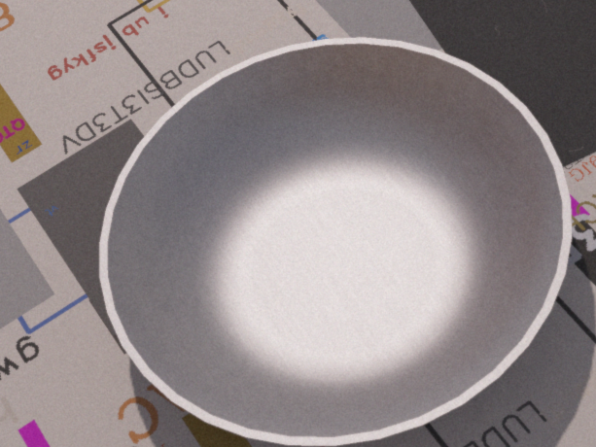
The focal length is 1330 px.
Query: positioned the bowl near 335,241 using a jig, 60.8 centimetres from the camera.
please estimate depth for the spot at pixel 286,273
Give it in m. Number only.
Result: 0.603
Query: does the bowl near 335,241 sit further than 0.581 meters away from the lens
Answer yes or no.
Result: Yes.
